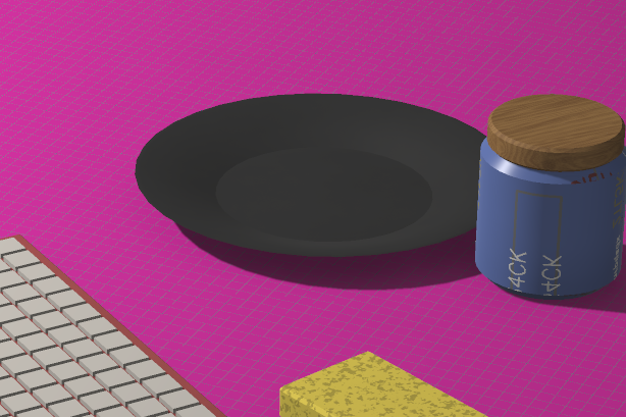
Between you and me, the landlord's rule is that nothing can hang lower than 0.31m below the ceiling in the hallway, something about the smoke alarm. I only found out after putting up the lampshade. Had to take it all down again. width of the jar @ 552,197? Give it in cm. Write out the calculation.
Distance from the camera ≈ 188.6 cm
Opposite edges: (479, 192), (625, 201)
Span in the image = √((625 − 479)² + (201 − 192)²) = 146 px
Focal length ≈ 3250 px
True span = distance from the camera × span in the image ÷ focal length = 188.6 × 146 ÷ 3250 = 8.5 cm
